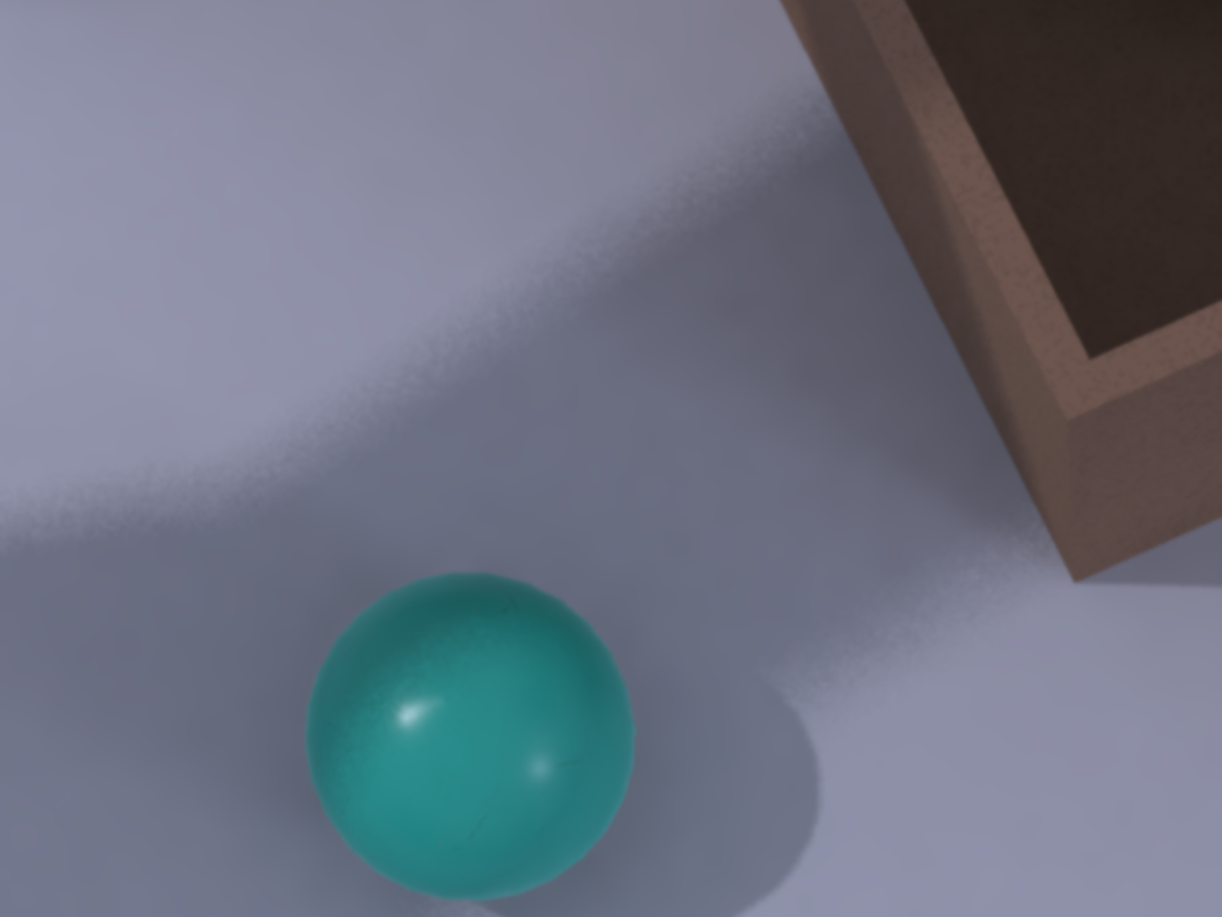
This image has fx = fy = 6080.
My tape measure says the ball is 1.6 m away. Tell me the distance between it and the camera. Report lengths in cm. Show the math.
Depth = 160.0 cm, as given
Answer: 160.0 cm
